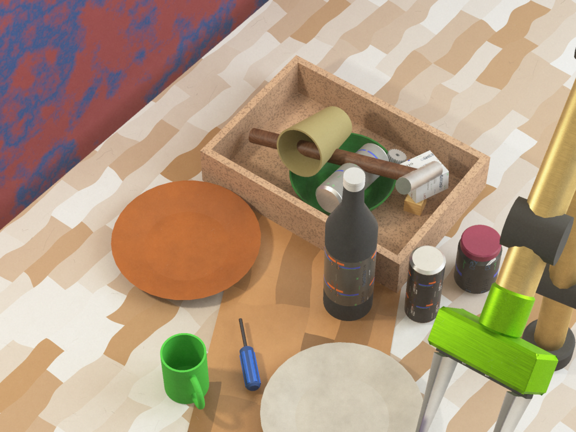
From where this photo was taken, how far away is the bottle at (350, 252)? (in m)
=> 2.1 m
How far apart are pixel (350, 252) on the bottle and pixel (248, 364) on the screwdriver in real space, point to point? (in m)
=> 0.23 m
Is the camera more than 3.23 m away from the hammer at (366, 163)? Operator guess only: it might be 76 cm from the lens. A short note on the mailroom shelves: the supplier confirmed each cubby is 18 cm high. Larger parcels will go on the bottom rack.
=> no
